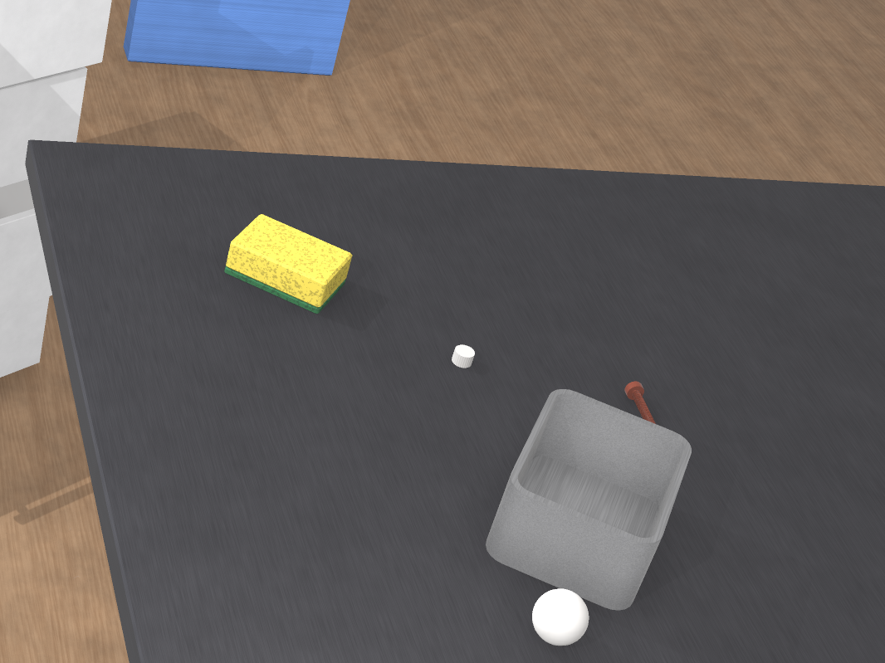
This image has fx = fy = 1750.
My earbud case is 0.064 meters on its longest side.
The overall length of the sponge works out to 0.1 meters.
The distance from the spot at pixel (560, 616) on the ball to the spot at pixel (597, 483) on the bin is 0.2 meters.
